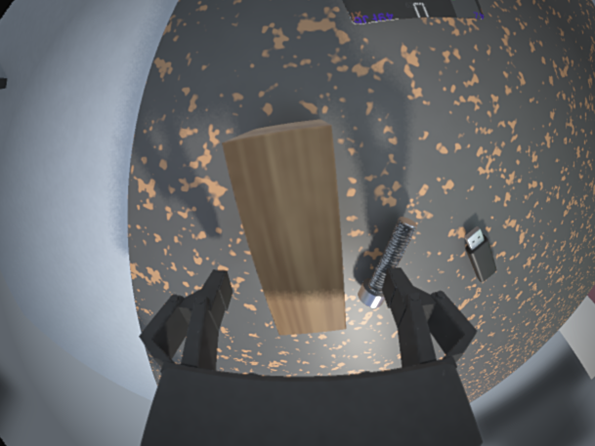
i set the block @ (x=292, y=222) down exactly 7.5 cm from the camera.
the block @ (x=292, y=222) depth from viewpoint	7.5 cm
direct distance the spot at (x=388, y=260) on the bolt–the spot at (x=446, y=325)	5.2 cm
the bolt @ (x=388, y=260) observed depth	12.7 cm
